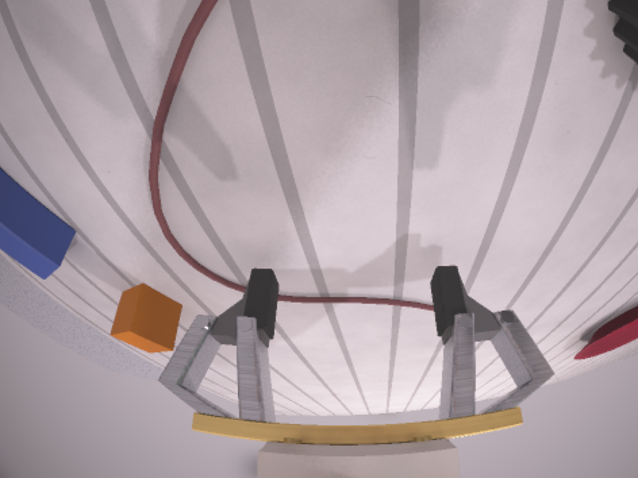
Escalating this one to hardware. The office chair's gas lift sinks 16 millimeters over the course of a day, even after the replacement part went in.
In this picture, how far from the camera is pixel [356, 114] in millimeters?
The z-distance from the camera to pixel [356, 114] is 90 millimeters.
